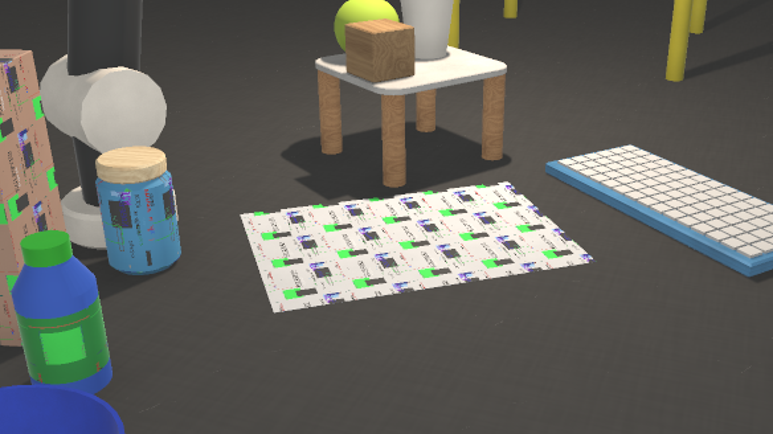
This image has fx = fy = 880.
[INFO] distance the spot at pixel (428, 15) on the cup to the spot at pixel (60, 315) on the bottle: 58 centimeters
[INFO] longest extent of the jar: 11 centimeters
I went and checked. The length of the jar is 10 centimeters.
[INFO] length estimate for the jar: 10 centimeters
